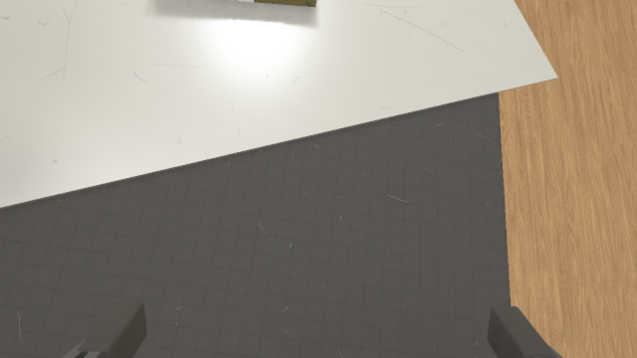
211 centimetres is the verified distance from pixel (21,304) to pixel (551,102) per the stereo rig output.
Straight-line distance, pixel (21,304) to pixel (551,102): 211 centimetres.
